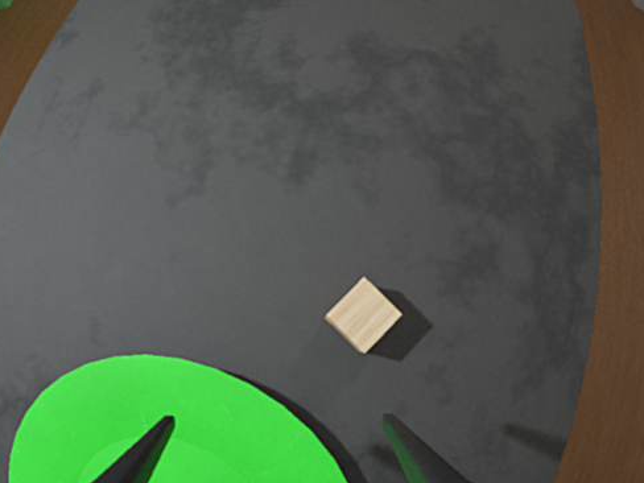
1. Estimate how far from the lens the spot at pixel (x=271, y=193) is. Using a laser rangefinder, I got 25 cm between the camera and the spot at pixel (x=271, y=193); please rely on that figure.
25 cm
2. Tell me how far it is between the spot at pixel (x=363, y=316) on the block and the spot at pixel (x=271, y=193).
~9.9 cm
